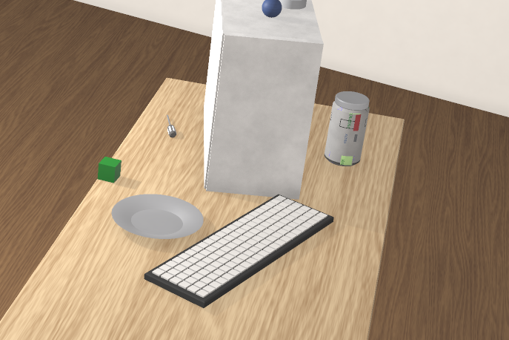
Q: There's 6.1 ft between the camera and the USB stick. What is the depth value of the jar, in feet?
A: ~8.2 ft
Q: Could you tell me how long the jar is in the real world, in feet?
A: ~0.5 ft
